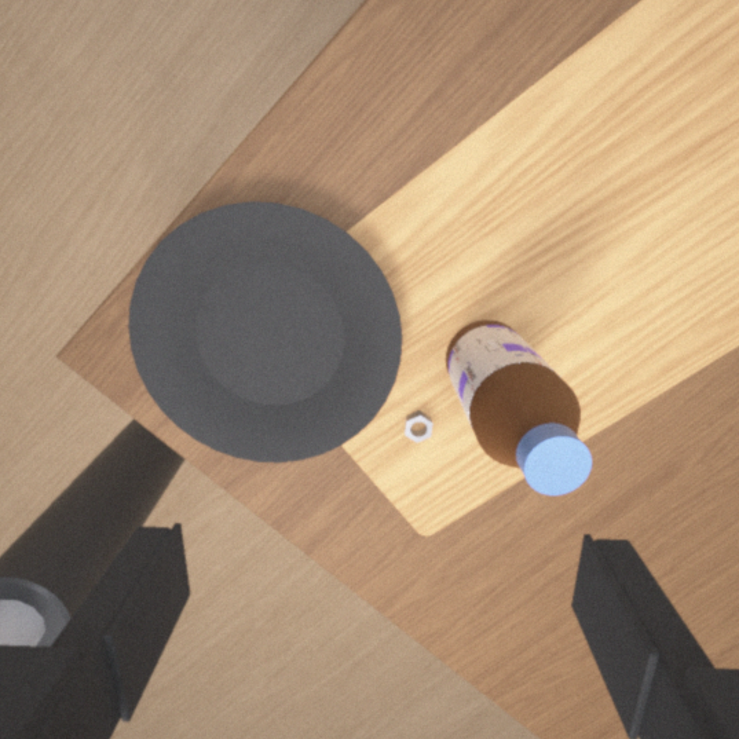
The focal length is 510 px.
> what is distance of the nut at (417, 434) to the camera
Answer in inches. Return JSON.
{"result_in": 15.1}
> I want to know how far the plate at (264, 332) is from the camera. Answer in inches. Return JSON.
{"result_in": 14.1}
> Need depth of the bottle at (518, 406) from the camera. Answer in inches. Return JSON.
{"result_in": 9.9}
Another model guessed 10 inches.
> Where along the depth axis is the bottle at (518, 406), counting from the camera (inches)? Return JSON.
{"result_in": 9.9}
